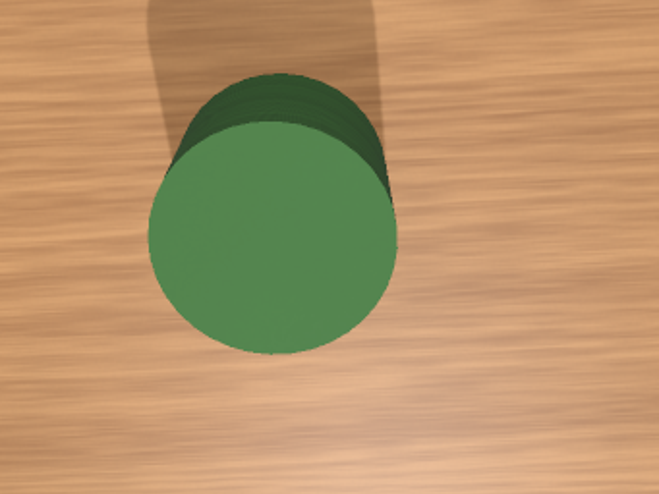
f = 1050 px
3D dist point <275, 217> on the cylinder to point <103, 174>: 4.8 centimeters
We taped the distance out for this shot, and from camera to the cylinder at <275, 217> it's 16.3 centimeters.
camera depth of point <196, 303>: 16.8 centimeters
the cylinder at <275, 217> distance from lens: 16.3 centimeters
